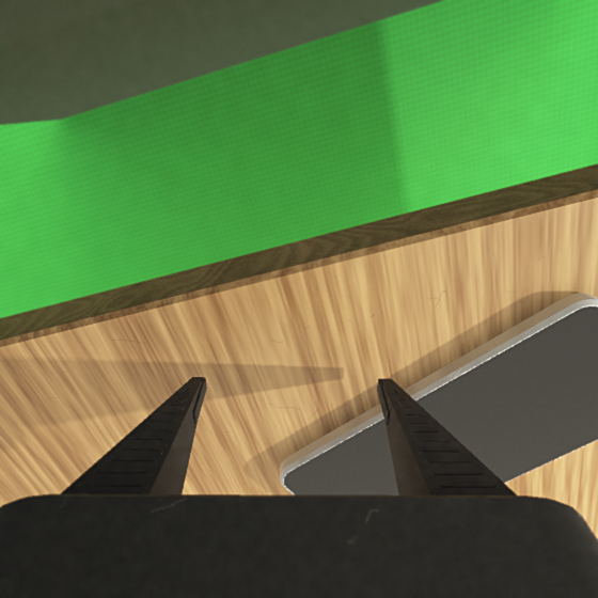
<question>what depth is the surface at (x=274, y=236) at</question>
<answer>Around 106.3 cm</answer>
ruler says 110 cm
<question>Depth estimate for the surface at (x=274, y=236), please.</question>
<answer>110 cm</answer>
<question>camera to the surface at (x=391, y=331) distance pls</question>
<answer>Around 15.5 cm</answer>
